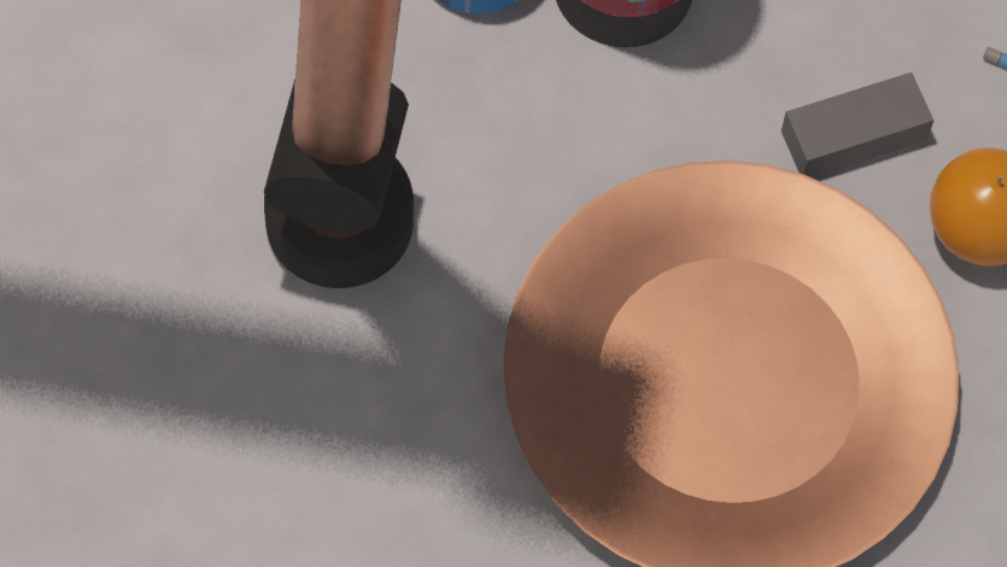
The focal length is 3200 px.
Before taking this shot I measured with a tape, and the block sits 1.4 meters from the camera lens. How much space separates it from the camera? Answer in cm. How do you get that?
Depth ≈ 140.0 cm (from the question)
So the depth is 140.0 cm.
